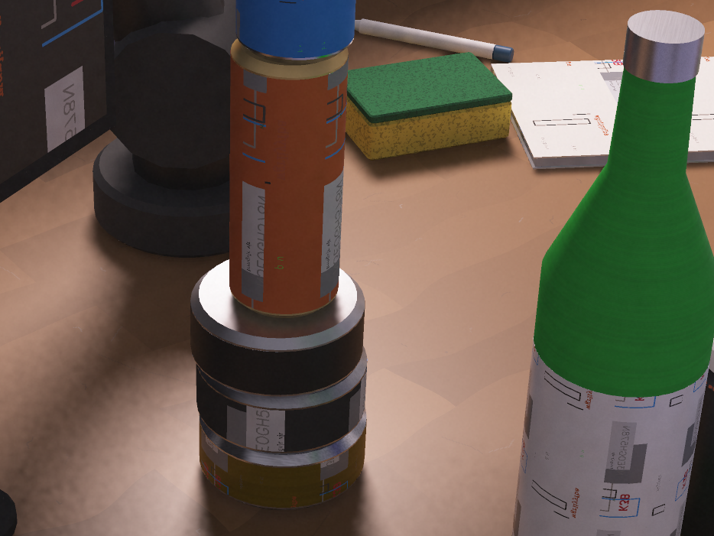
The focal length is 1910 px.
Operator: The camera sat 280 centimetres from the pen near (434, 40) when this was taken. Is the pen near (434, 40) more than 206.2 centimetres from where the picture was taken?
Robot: Yes.
